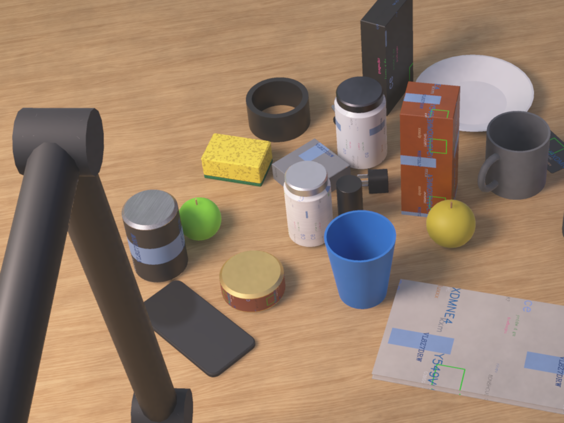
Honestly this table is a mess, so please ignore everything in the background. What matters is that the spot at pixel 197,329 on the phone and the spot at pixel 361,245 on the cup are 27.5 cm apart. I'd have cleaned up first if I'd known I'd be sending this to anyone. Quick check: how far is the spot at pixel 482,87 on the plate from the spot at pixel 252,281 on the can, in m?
about 0.607 m
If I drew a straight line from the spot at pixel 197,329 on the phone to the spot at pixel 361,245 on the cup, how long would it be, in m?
0.275 m
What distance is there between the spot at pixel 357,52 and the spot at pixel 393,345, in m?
about 0.699 m
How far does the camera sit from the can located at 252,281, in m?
about 1.874 m
